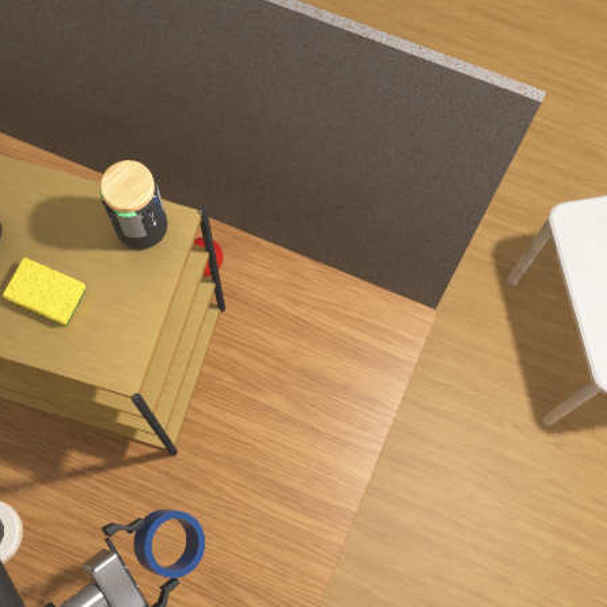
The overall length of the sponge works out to 0.1 meters.
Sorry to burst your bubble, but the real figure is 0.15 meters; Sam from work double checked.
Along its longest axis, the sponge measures 0.15 meters.
